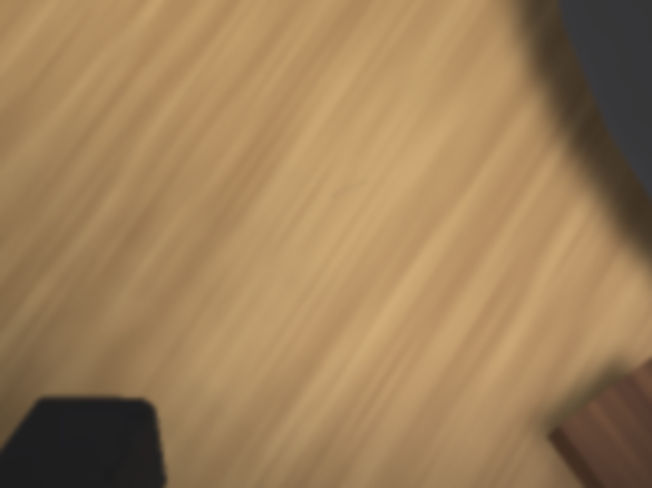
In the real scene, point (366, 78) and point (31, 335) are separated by 83 millimeters, point to point.
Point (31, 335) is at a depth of 257 millimeters.
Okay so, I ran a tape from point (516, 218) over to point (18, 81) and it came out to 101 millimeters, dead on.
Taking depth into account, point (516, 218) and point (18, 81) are 101 millimeters apart.
